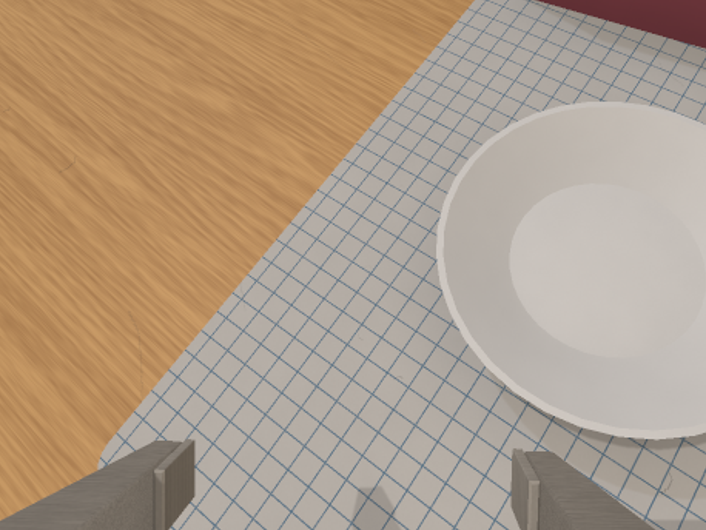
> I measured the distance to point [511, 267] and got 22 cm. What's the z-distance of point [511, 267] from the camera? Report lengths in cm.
22 cm
